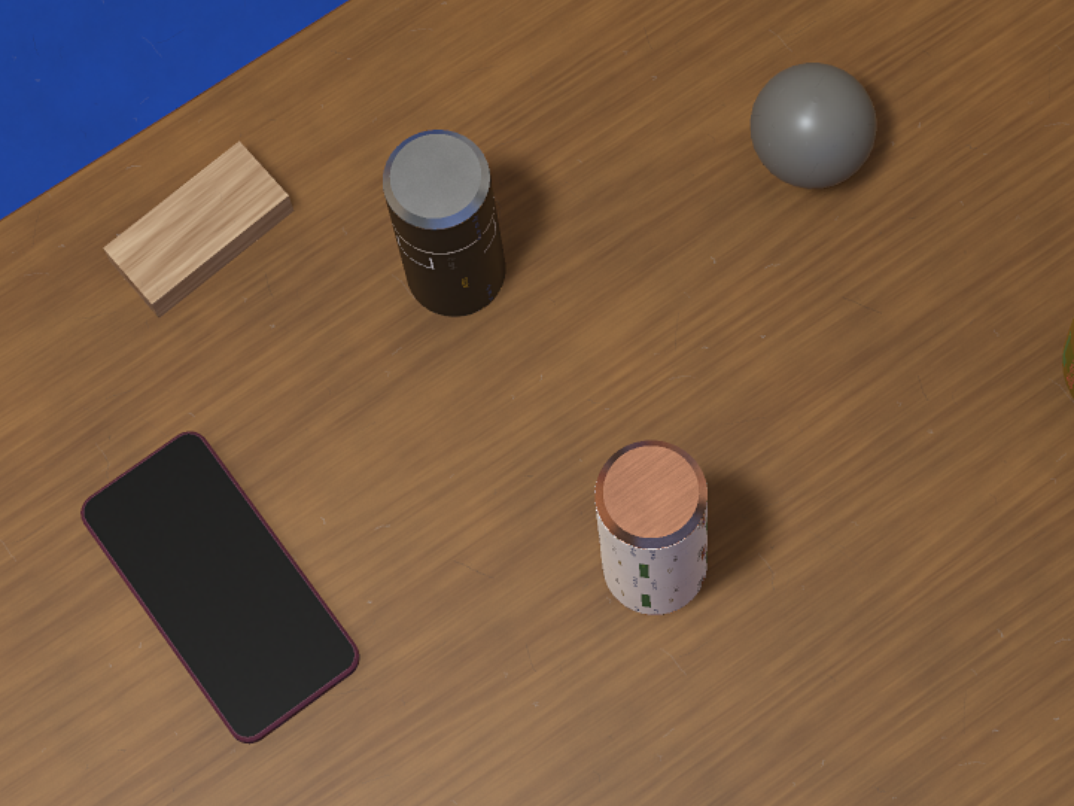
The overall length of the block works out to 0.3 feet.
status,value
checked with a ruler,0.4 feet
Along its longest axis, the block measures 0.4 feet.
